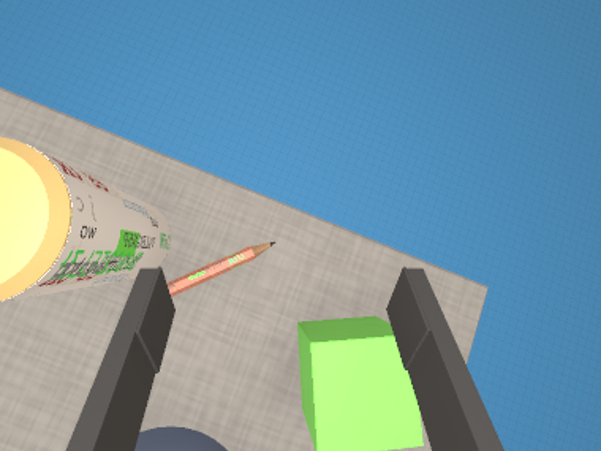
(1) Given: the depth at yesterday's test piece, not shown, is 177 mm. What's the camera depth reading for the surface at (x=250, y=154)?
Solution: 854 mm
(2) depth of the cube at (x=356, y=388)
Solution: 180 mm
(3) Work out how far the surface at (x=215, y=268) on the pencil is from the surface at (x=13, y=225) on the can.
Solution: 134 mm
